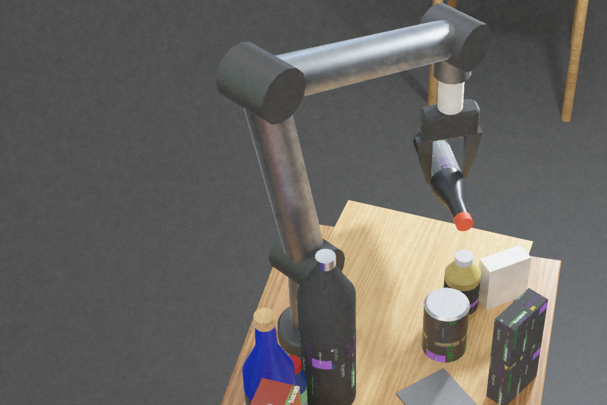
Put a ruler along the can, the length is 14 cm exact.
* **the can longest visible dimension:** 14 cm
